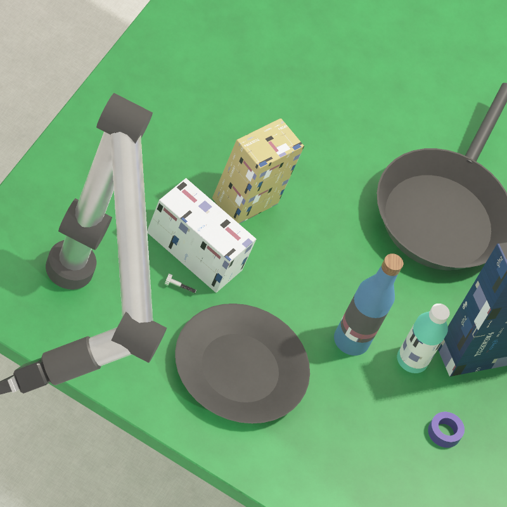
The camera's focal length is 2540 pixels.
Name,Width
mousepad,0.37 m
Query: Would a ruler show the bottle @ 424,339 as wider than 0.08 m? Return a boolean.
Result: false
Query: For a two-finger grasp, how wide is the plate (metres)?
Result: roughly 0.22 m
